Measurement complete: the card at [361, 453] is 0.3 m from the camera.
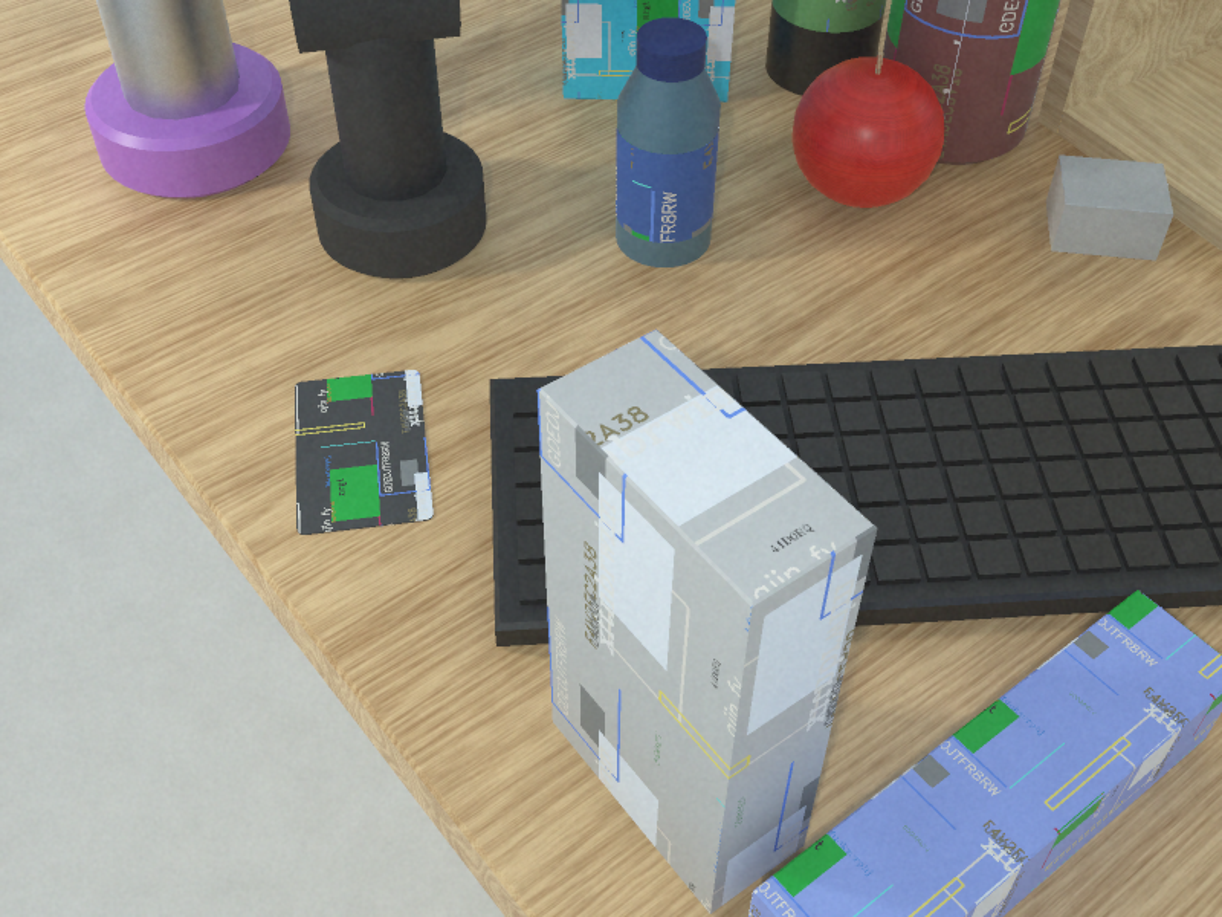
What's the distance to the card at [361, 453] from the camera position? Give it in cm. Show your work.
Distance = 30.0 cm (your figure)
So the depth is 30.0 cm.
